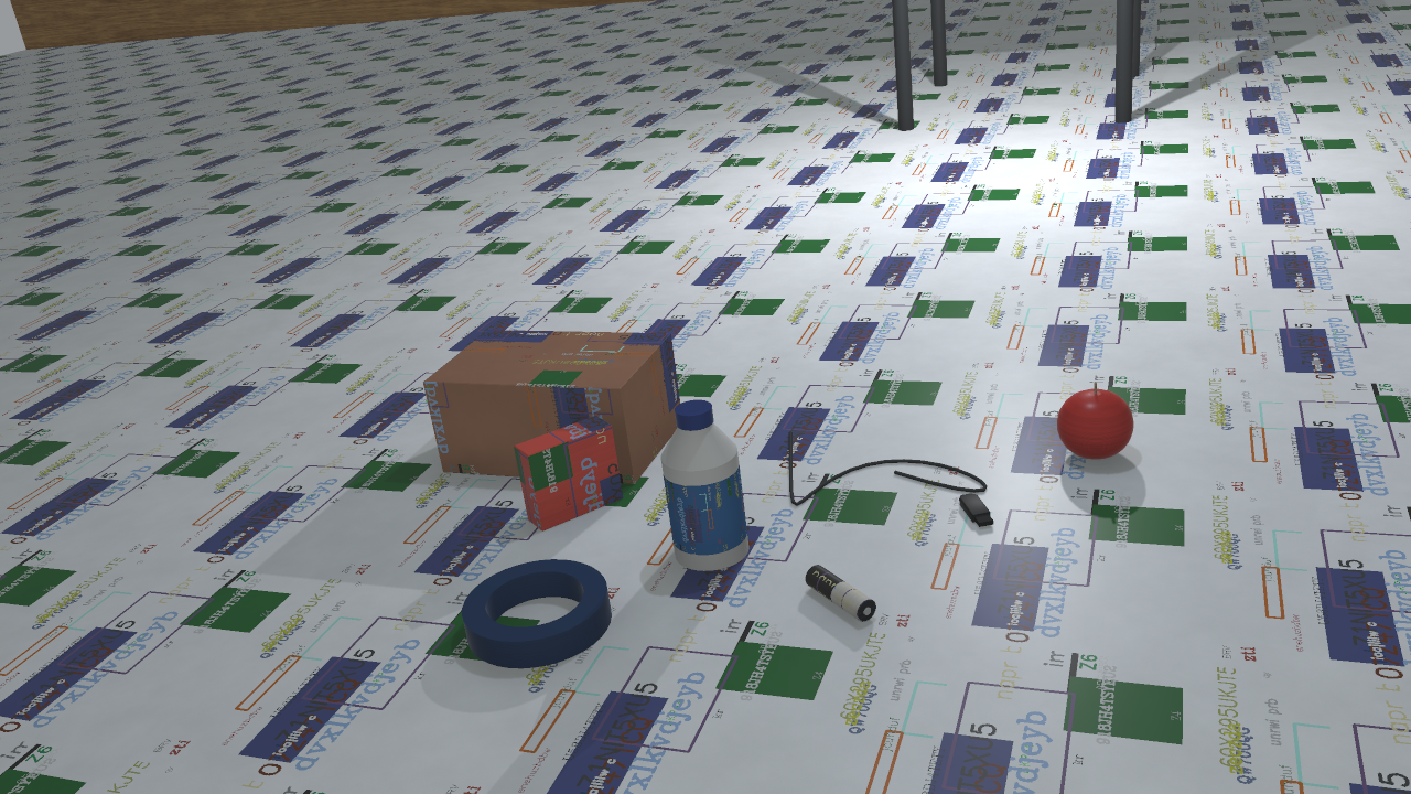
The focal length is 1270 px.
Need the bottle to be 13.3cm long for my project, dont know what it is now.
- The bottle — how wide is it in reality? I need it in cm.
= 6
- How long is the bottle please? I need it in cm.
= 14
